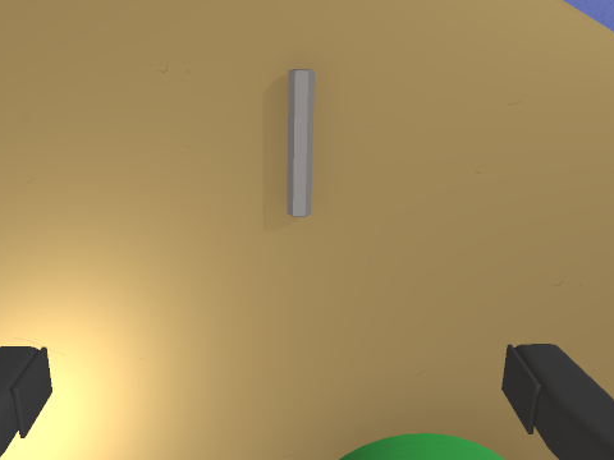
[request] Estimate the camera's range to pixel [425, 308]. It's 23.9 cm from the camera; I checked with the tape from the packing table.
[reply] 23.9 cm
